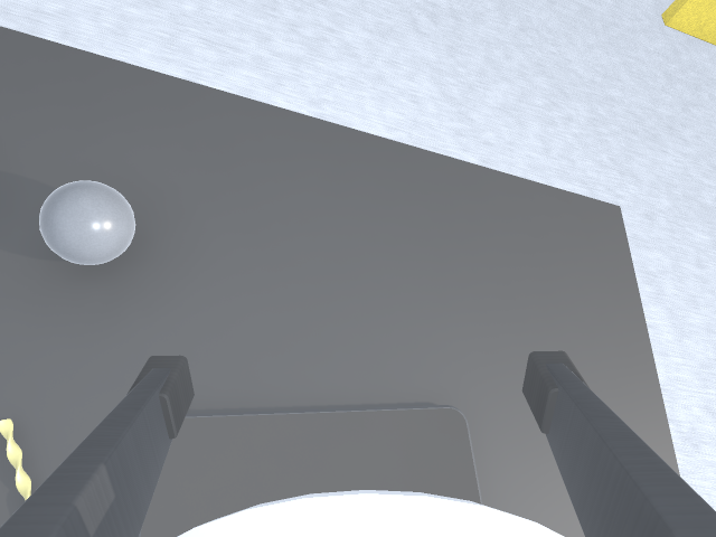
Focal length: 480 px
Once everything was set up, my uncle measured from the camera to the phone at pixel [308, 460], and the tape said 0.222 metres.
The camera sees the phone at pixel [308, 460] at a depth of 0.222 metres.
